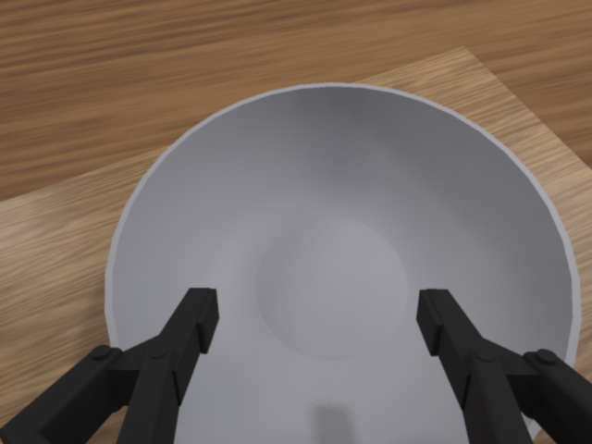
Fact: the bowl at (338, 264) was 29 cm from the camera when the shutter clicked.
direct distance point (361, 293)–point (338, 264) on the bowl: 3 cm.
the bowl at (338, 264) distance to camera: 29 cm.
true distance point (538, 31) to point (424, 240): 30 cm.
